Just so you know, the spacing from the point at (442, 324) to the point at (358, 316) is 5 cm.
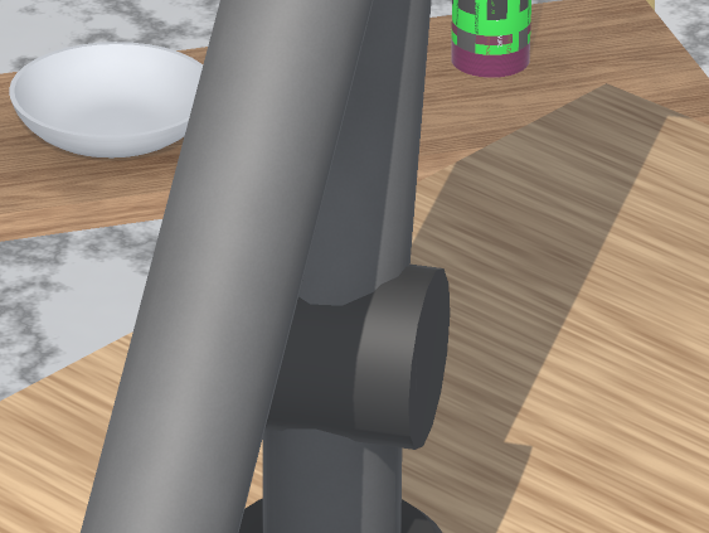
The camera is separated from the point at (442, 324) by 151.9 cm.
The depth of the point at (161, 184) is 293 cm.
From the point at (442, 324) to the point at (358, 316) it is 5 cm.
